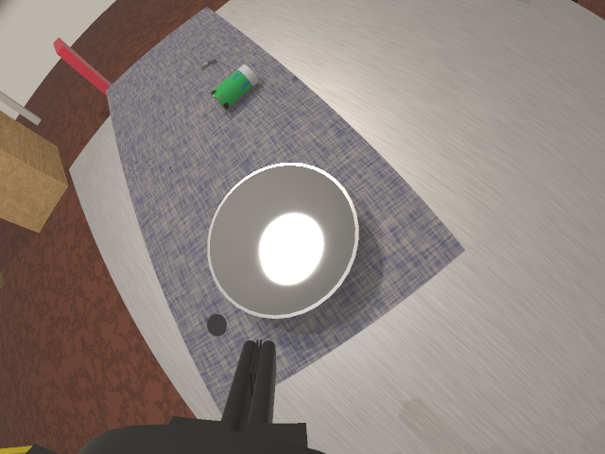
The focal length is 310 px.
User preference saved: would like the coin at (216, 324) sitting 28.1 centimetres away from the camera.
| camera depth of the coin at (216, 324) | 30.9 centimetres |
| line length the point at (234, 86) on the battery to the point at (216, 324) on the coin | 29.7 centimetres |
